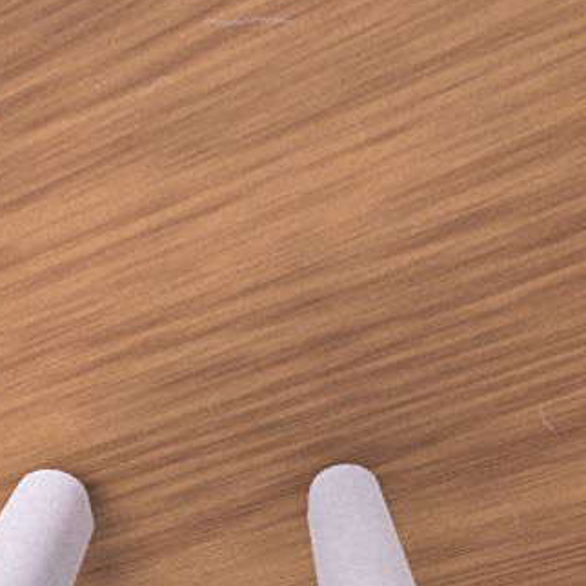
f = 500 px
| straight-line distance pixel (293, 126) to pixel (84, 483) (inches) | 3.1 |
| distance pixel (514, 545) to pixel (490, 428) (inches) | 1.3 |
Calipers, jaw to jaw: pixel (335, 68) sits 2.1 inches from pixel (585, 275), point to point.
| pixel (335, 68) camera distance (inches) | 3.1 |
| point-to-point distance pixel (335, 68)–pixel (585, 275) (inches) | 2.1 |
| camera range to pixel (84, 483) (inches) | 3.7 |
